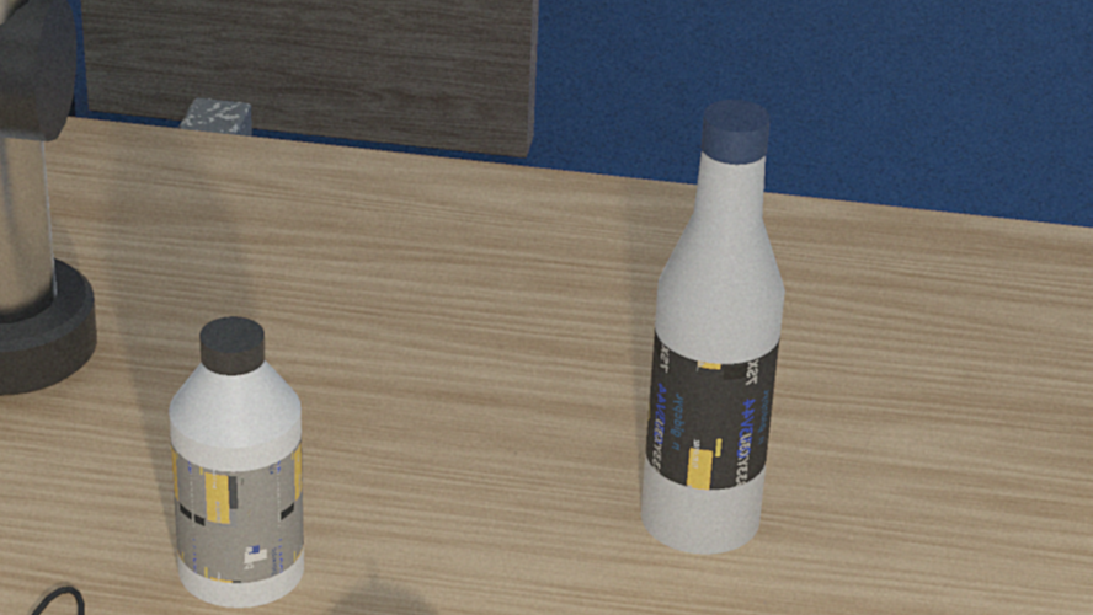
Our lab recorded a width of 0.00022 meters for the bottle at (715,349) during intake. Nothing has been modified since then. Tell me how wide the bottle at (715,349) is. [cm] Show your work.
0.00022 meters can't be right, so I'll go by the picture.
Distance from the camera ≈ 126.5 cm
Opposite edges: (655, 321), (780, 331)
Apparent size = sqrt((780 - 655)^2 + (331 - 321)^2) = 125 px
Focal length ≈ 2680 px
Real size = distance from the camera * apparent size / focal length = 126.5 * 125 / 2680 = 5.9 cm
